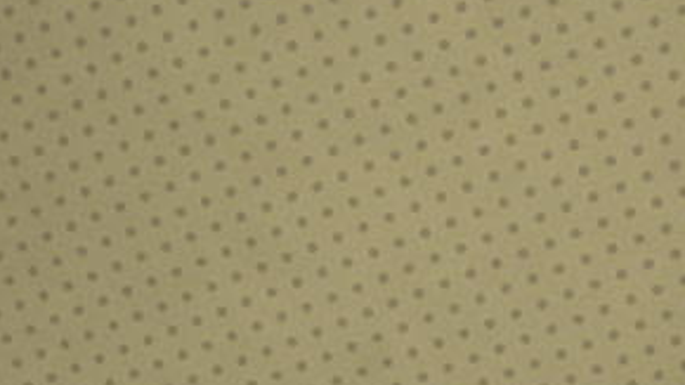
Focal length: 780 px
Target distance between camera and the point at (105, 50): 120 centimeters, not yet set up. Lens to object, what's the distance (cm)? 27.8 centimeters.
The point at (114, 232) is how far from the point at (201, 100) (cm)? 5.8 centimeters.
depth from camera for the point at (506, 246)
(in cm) 28.8 centimeters.
